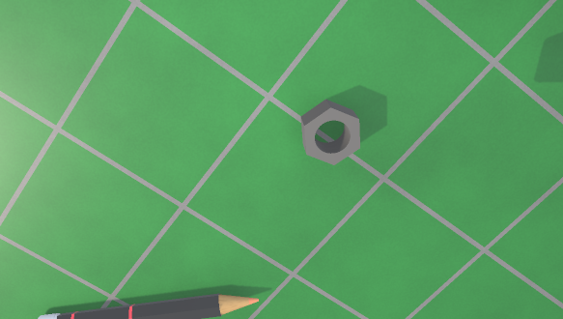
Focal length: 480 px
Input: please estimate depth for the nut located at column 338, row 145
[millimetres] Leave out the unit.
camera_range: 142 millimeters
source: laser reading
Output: 142
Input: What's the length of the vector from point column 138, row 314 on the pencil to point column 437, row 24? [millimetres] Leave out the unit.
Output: 130
